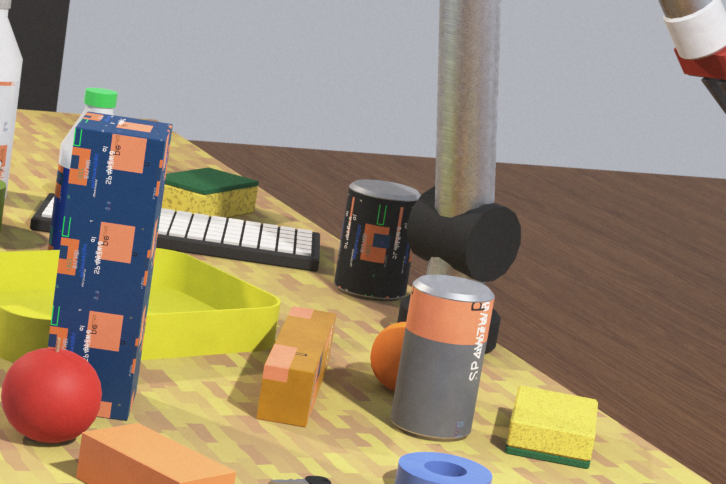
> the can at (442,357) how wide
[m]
Roughly 0.06 m
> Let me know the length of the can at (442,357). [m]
Roughly 0.13 m
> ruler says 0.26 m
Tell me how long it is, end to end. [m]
0.26 m
